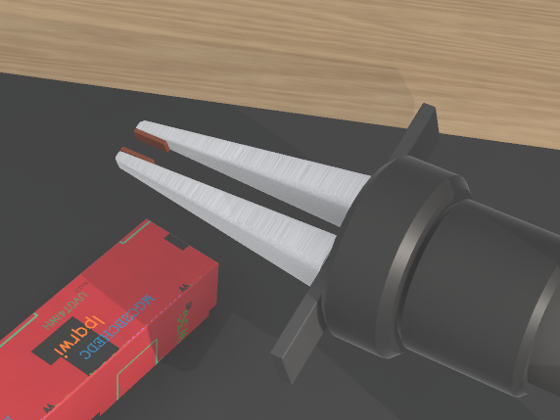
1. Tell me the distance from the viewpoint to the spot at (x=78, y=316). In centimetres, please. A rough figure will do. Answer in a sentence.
That's 76 cm.
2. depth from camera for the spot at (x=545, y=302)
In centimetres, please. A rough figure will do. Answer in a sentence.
It's 55 cm away.
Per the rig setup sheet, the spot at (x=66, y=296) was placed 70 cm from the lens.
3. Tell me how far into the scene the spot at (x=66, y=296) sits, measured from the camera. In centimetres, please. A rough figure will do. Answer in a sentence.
That's 70 cm.
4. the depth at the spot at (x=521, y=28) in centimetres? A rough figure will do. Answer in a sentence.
It's 202 cm away.
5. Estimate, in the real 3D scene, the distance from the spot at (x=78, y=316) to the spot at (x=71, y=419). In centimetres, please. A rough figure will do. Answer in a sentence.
It comes to 5 cm.
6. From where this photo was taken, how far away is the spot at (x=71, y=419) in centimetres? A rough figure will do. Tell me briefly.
67 cm.
